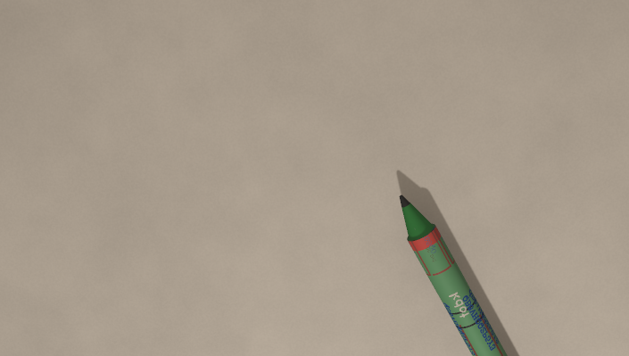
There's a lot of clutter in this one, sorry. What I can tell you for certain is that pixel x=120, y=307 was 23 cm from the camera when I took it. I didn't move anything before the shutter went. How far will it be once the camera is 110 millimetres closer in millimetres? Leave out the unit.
120
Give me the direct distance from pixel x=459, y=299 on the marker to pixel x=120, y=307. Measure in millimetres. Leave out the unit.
135
